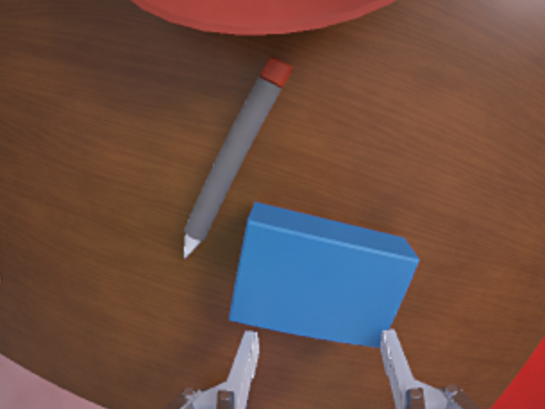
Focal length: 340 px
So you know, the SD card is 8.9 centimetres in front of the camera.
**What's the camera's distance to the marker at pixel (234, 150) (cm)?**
roughly 14.7 centimetres

